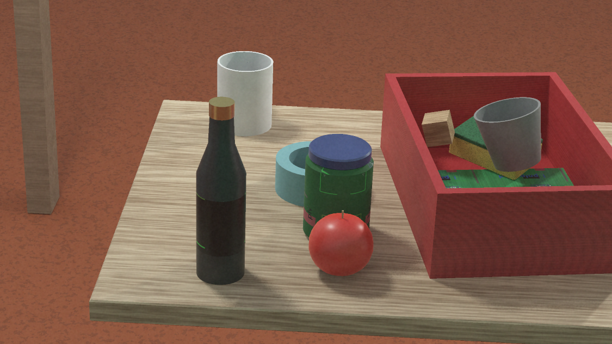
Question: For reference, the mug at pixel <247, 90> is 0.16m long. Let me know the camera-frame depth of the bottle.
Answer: Around 1.76m

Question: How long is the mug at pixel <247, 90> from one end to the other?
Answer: 0.16m

